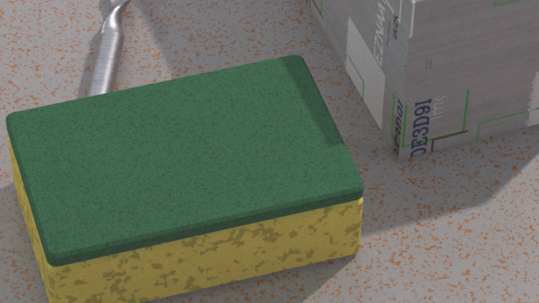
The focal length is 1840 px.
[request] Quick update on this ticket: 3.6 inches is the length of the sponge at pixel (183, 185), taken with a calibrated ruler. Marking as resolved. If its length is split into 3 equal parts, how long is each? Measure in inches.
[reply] 1.2 inches
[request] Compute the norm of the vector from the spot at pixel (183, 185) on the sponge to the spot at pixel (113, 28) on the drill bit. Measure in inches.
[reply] approximately 3.8 inches
